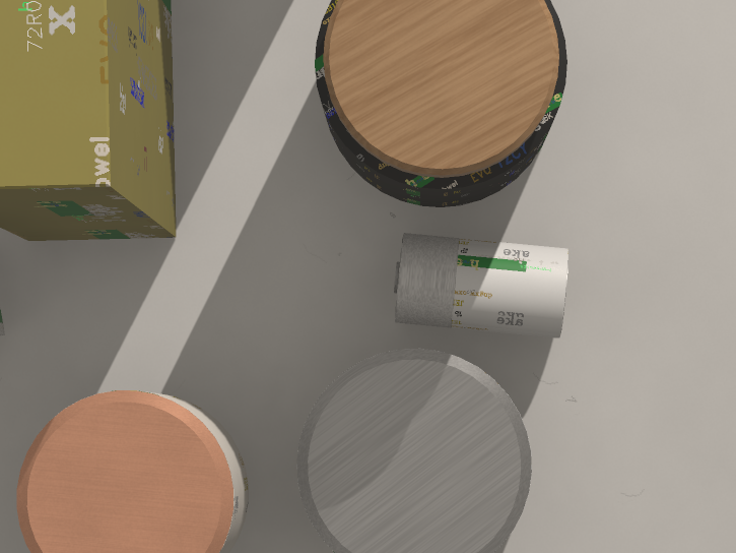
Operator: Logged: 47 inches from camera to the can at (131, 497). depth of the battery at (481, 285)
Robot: About 50.1 inches.
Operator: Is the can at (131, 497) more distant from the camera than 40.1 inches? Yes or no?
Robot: Yes.
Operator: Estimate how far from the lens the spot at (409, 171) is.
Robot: About 46.7 inches.
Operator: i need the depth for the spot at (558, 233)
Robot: About 51.4 inches.
